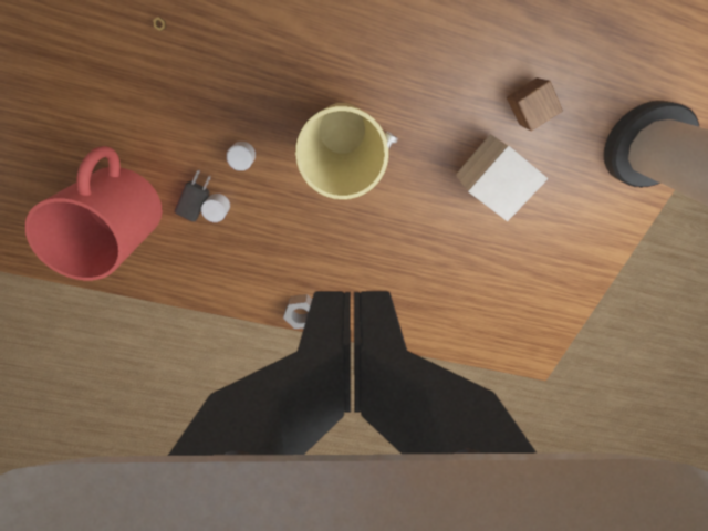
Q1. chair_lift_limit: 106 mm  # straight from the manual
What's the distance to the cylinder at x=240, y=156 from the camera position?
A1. Roughly 431 mm

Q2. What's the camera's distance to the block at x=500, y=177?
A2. Roughly 414 mm

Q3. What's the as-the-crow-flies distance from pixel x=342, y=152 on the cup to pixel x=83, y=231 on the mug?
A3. Roughly 298 mm

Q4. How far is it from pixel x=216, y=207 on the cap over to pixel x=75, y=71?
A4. Roughly 183 mm

